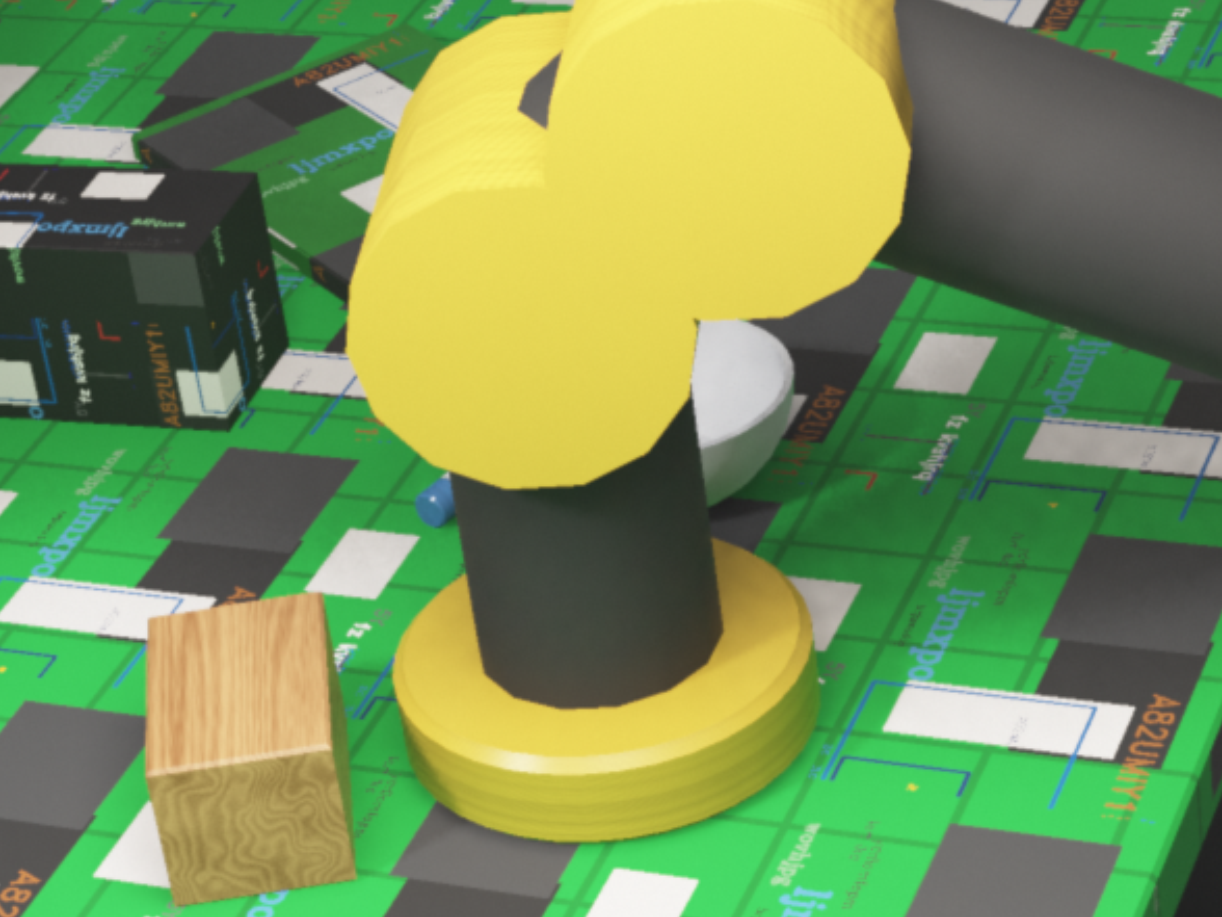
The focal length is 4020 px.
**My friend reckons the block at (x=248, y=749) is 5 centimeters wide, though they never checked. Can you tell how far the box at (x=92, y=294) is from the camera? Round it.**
156 centimeters

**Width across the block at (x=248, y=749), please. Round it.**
6 centimeters

